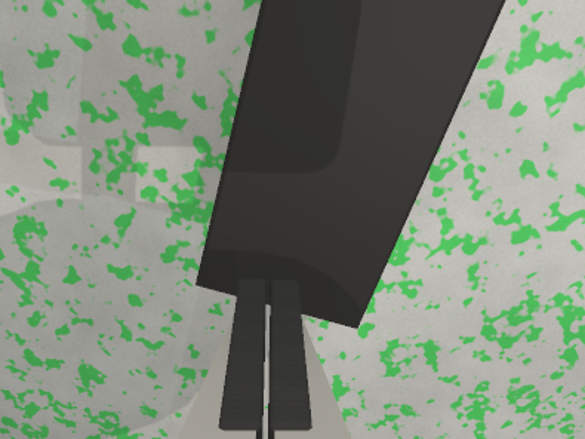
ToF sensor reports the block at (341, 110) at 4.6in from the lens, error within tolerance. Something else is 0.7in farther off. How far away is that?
5.3in.
